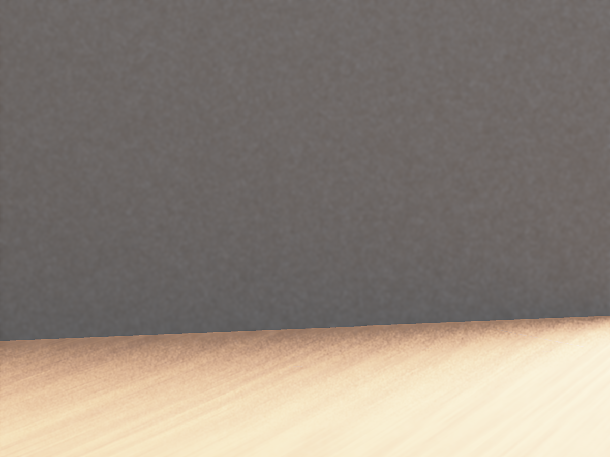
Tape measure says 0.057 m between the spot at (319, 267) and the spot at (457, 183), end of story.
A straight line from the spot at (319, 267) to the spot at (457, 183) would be 0.057 m long.
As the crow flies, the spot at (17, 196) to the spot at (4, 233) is 0.013 m.
